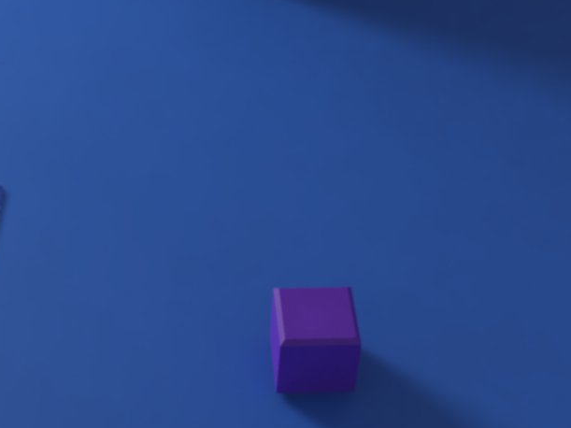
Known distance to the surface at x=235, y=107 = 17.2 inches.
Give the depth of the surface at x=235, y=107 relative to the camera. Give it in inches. 17.2 inches
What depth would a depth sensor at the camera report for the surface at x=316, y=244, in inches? About 15.4 inches
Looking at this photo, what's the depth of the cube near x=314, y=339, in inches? About 13.1 inches
